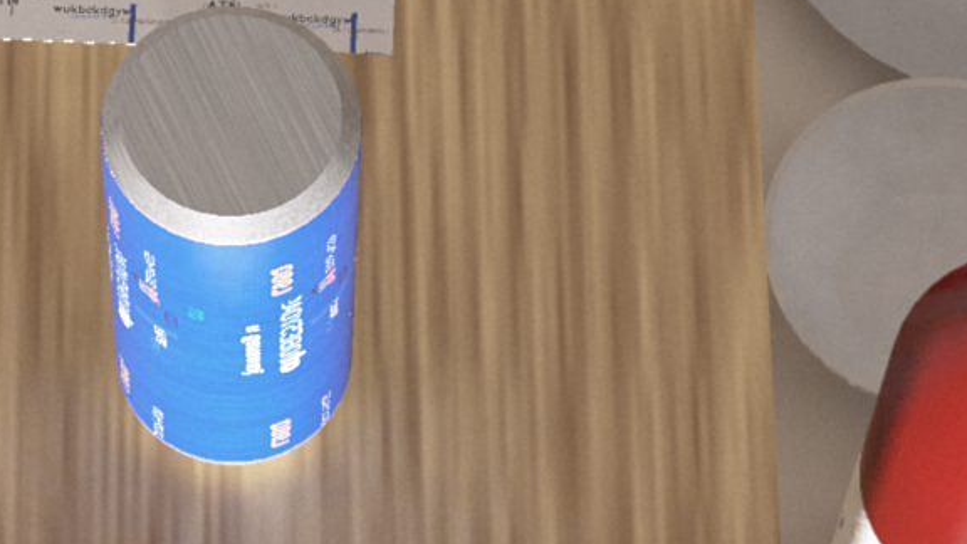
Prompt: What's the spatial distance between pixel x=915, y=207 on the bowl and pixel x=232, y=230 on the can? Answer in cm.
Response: 75.7 cm

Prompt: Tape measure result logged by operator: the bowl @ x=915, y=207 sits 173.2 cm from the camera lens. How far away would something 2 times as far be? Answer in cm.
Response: 346.4 cm

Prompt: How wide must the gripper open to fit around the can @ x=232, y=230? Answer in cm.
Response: 5.2 cm

